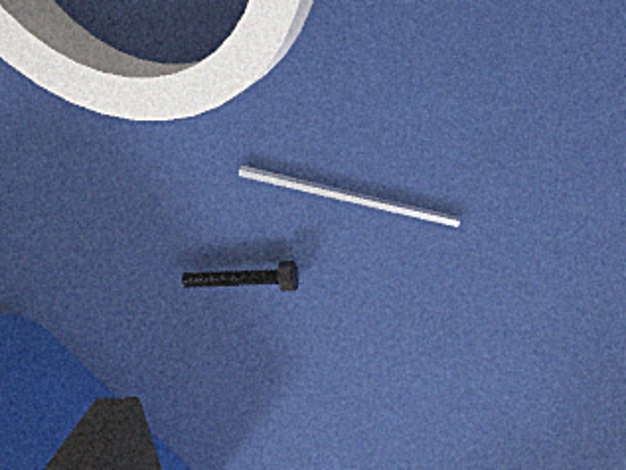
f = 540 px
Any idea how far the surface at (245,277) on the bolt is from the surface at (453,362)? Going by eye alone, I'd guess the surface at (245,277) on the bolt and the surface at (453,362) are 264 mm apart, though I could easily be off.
Approximately 91 mm.
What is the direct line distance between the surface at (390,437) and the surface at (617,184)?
It's about 147 mm.
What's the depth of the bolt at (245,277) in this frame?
Estimated at 207 mm.
